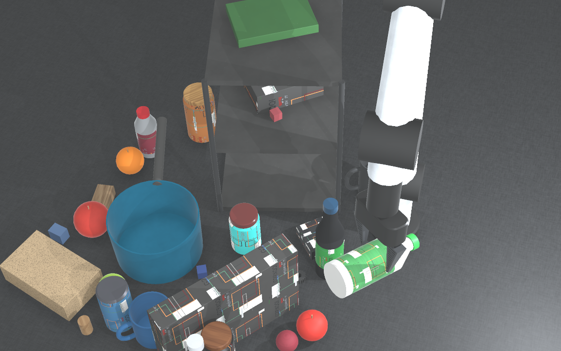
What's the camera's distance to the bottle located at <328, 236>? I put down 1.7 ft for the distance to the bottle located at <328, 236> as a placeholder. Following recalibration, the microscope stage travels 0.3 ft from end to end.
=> 6.1 ft
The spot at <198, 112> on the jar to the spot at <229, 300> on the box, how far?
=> 1.8 ft
